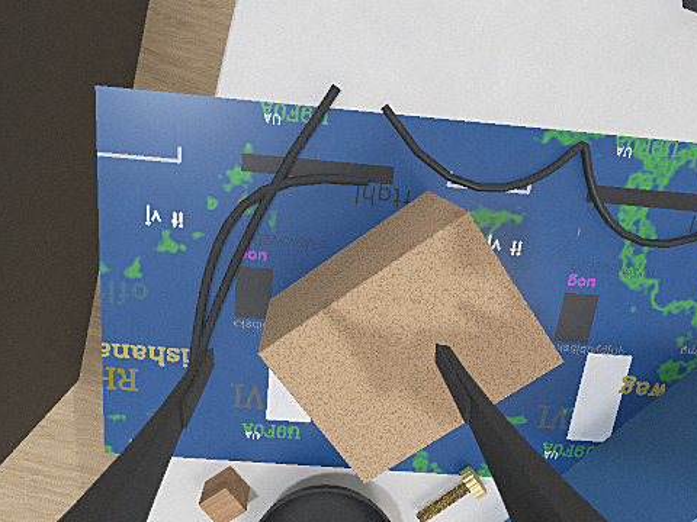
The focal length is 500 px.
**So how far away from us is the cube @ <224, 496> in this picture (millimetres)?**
380 millimeters

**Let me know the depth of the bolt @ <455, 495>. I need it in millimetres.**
408 millimeters

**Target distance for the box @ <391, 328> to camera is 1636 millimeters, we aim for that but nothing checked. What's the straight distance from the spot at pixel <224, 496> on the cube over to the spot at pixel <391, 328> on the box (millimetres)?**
213 millimeters

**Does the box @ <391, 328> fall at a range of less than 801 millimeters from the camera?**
yes

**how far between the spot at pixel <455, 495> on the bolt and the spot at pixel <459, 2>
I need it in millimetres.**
368 millimeters

